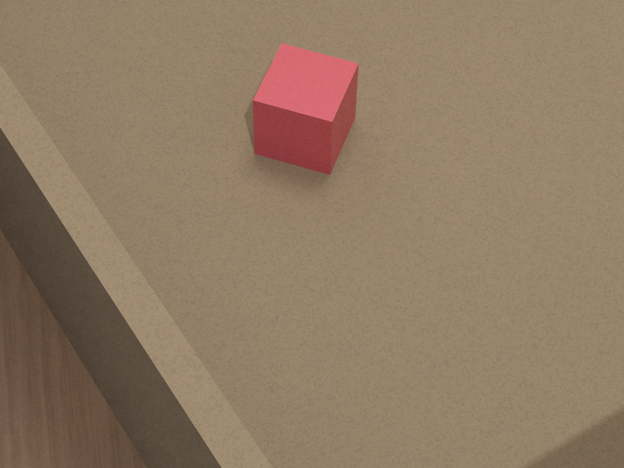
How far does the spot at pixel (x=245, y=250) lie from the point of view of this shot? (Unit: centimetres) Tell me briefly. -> About 38.5 cm.
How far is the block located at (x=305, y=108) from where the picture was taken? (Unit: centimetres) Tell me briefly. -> Looks like 38.5 cm.
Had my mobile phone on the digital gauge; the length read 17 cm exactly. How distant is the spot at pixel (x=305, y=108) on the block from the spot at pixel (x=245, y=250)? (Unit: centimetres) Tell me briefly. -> Just about 4.4 cm.
